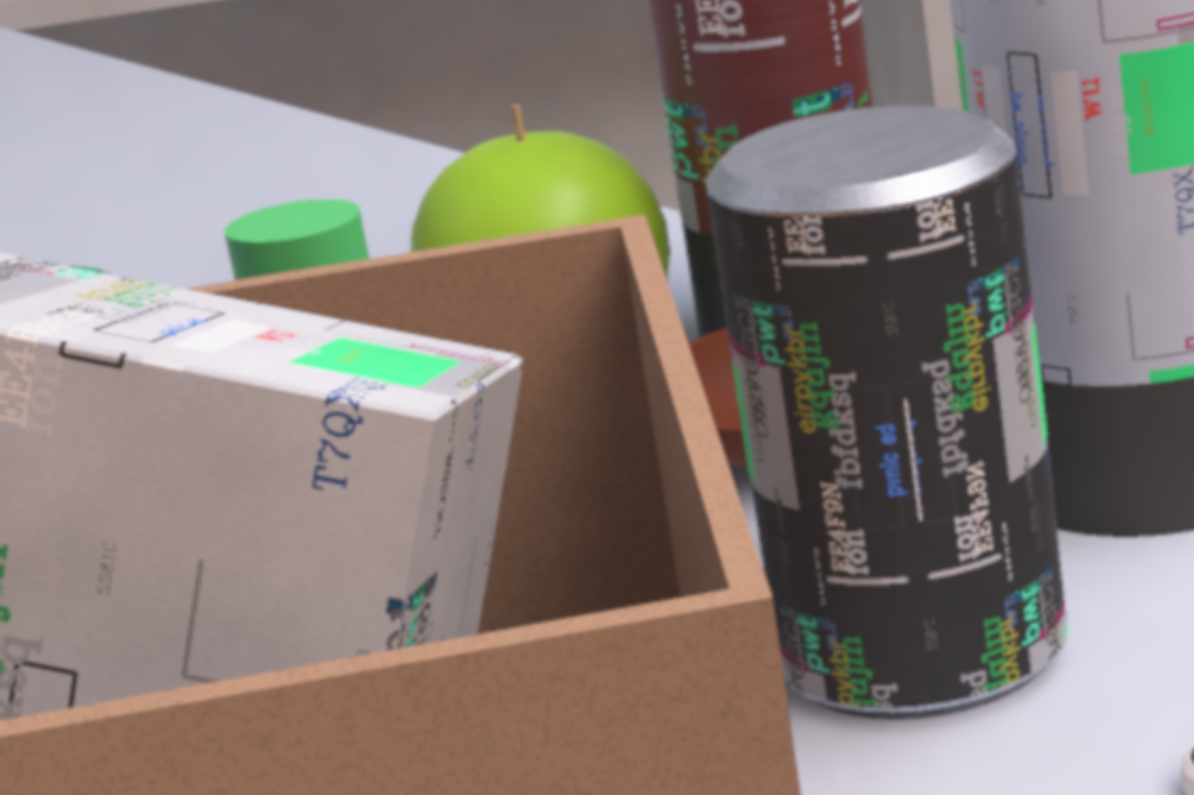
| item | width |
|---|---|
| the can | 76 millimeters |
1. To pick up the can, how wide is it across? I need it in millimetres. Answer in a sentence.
That's given as 76 millimeters.
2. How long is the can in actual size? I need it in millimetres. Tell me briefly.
157 millimeters end to end.
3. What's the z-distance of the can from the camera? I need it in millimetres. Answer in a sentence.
The camera is 748 millimeters from the can.
